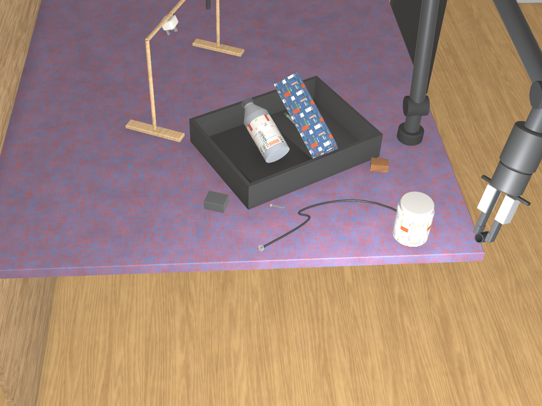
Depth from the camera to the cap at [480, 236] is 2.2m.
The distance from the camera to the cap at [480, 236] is 2.2m.
